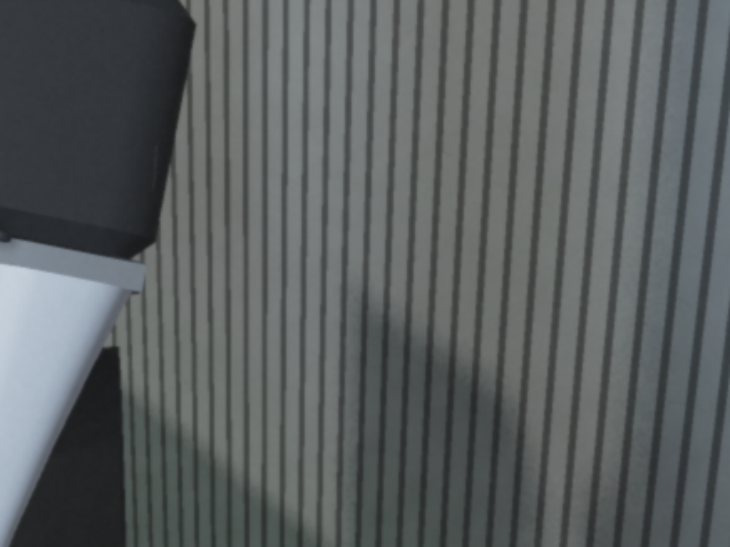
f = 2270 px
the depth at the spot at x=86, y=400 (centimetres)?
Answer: 68.8 centimetres
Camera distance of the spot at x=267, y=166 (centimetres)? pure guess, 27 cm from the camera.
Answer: 101.3 centimetres
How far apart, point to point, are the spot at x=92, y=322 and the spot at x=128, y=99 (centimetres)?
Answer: 4.1 centimetres
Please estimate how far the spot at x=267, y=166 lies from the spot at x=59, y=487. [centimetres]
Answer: 36.1 centimetres
